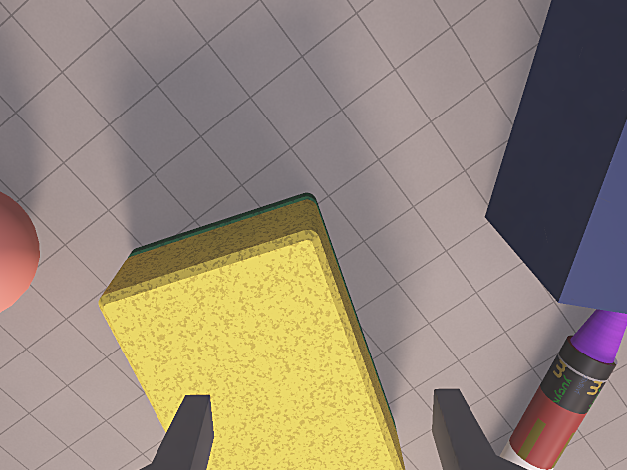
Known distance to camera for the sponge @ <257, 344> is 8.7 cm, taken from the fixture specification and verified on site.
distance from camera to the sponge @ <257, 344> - 8.7 cm
